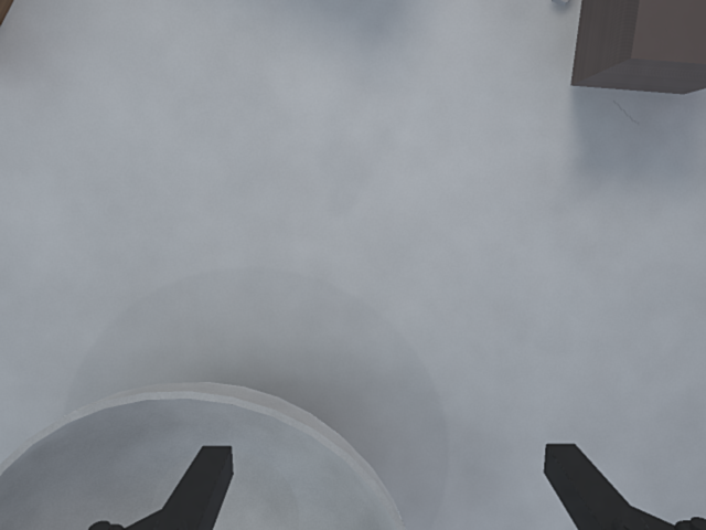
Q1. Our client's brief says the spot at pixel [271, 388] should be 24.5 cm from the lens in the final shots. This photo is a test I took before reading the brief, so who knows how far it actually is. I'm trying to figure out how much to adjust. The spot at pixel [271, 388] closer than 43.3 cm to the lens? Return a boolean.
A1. true

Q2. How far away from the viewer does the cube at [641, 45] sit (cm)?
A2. 19.6 cm

